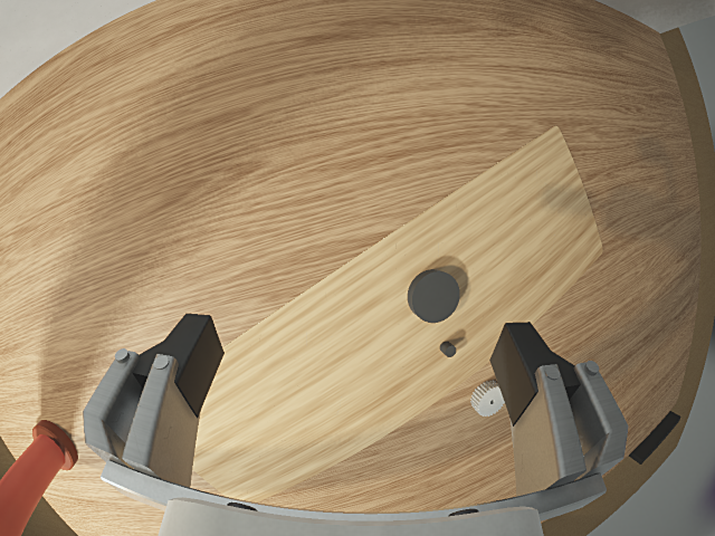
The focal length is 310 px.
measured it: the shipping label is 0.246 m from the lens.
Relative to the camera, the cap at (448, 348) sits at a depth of 0.342 m.
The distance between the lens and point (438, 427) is 0.38 m.
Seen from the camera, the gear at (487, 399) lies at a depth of 0.365 m.
